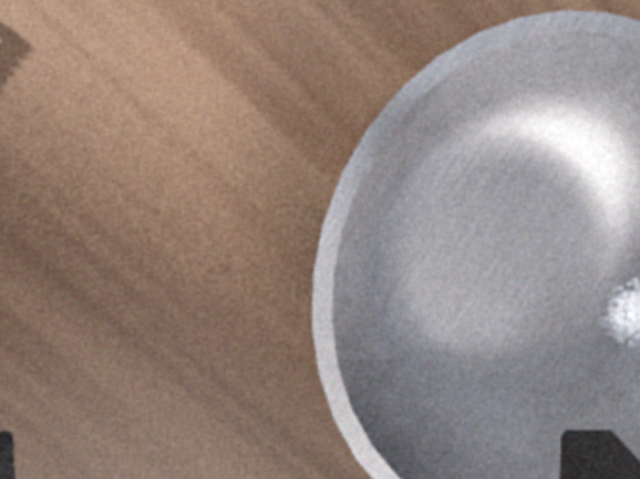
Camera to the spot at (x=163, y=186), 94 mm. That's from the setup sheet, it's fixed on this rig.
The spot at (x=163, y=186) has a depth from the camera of 94 mm.
